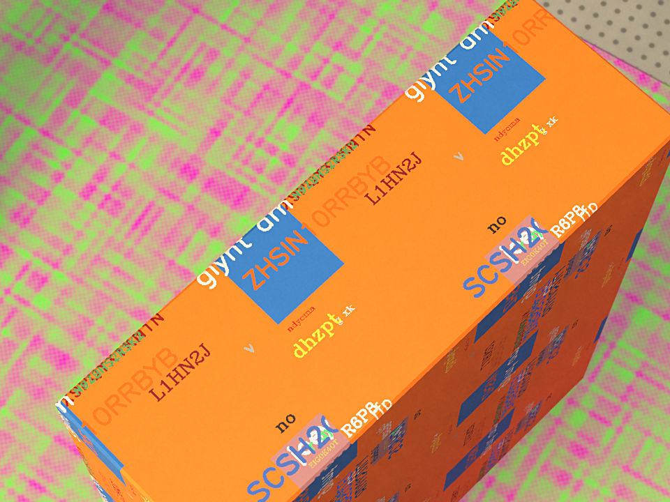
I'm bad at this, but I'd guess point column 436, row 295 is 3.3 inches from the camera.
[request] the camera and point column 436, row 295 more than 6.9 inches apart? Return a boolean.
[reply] True
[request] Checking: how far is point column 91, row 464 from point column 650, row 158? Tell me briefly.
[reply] The 3D distance between point column 91, row 464 and point column 650, row 158 comes to 6.5 inches.
